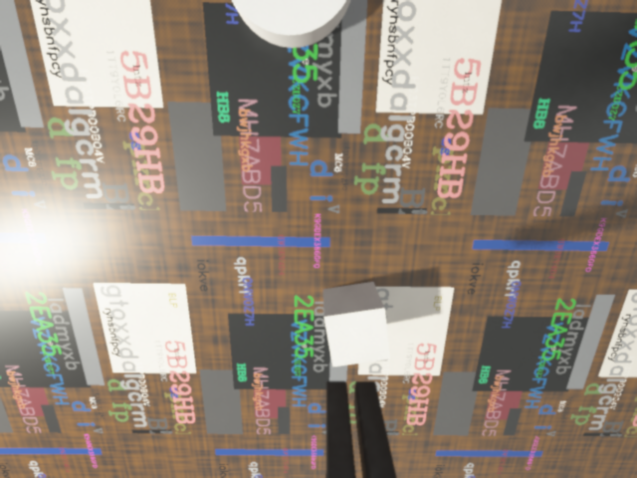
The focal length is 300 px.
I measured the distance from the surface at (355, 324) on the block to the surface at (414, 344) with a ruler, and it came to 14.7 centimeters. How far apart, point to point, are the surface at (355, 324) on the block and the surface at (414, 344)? 14.7 centimeters
